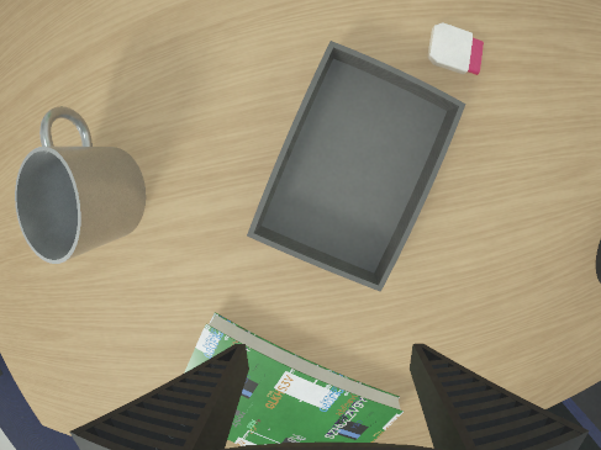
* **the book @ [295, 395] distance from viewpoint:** 0.258 m
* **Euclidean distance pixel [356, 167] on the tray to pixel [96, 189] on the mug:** 0.191 m
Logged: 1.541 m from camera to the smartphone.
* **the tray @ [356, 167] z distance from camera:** 0.232 m
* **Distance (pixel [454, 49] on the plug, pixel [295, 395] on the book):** 0.32 m
